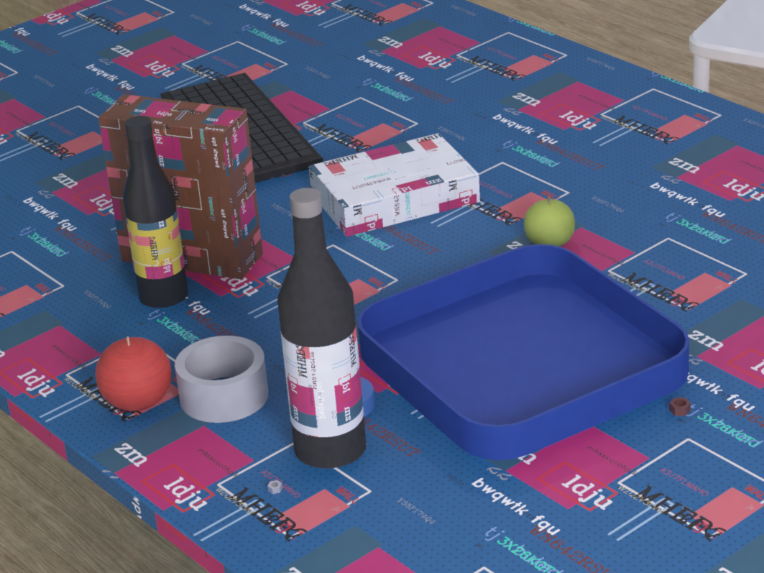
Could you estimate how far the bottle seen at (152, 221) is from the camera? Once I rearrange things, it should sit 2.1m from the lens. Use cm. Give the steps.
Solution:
True size ≈ 5.9 cm
Edges: (126, 215), (176, 208)
Apparent size = √((176 - 126)² + (215 - 208)²) = 50 px
Focal length ≈ 1930 px
Depth = focal length × true size / apparent size = 1930 × 5.9 / 50 = 227.7 cm
